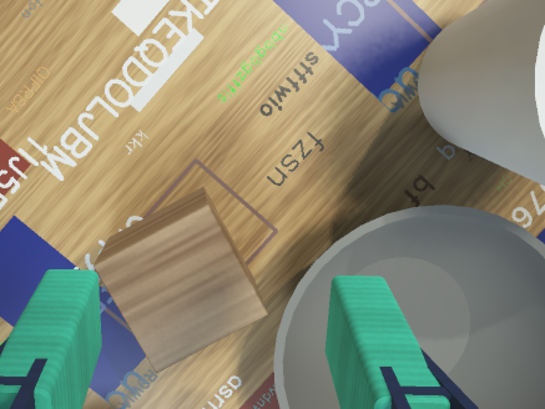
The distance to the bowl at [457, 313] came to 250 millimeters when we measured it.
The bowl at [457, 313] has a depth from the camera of 250 millimeters.
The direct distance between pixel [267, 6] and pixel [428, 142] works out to 79 millimeters.
